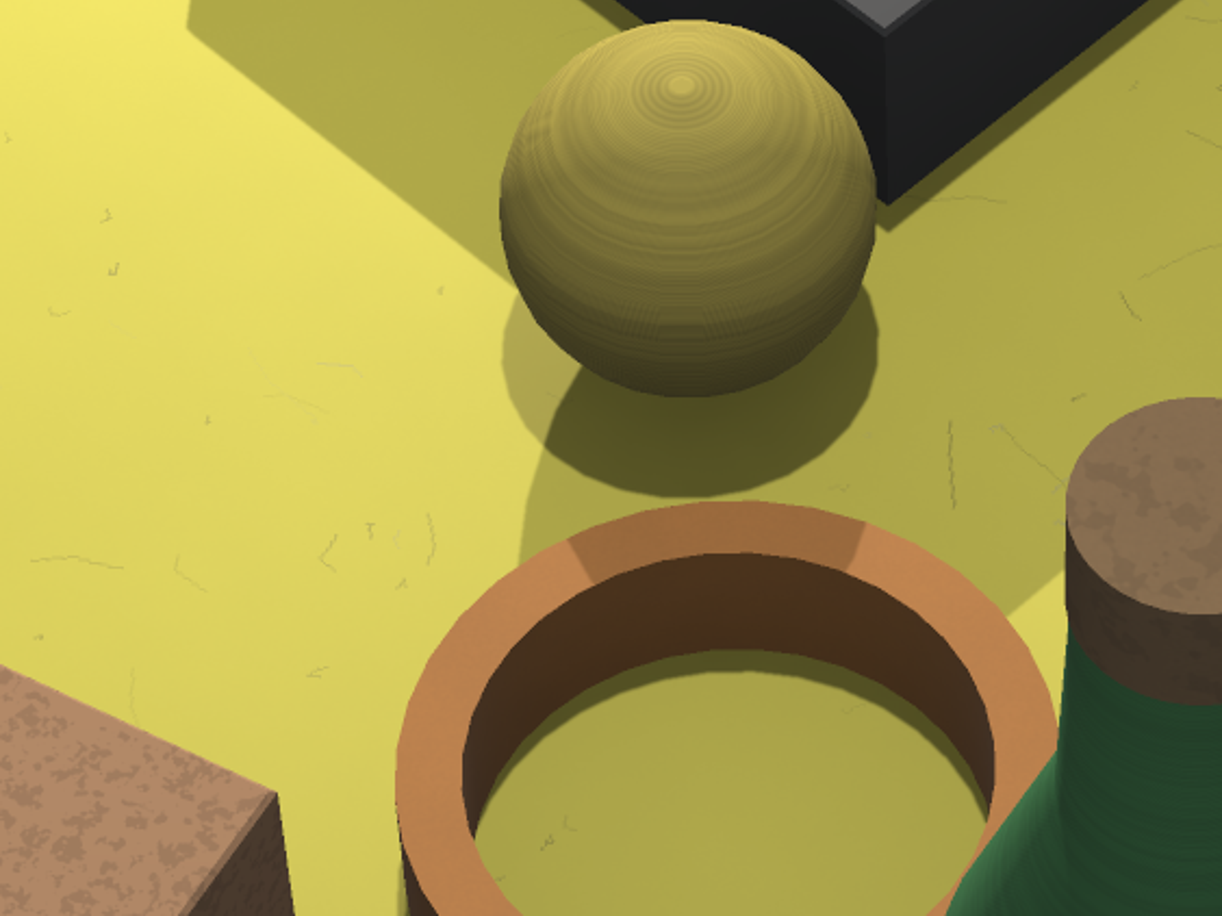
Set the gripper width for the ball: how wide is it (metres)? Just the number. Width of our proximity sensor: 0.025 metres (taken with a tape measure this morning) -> 0.056
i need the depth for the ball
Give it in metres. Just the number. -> 1.052
